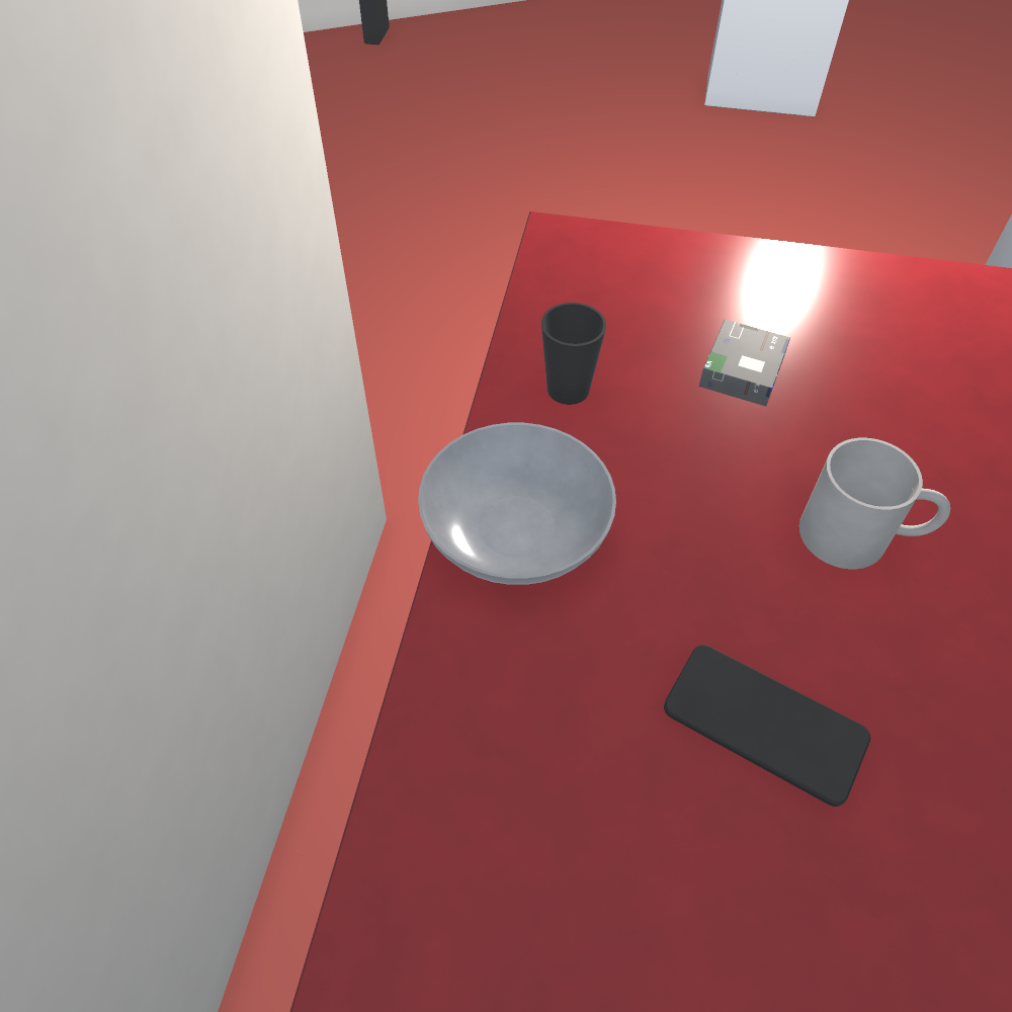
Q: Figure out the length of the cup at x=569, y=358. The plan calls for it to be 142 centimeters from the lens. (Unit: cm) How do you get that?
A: Depth ≈ 93.9 cm
Opposite edges: (573, 303), (573, 404)
Size in pixels = 404 - 303 = 101 px
Focal length ≈ 890 px
Physical size = depth · size in pixels / focal length = 93.9 · 101 / 890 = 10.7 cm
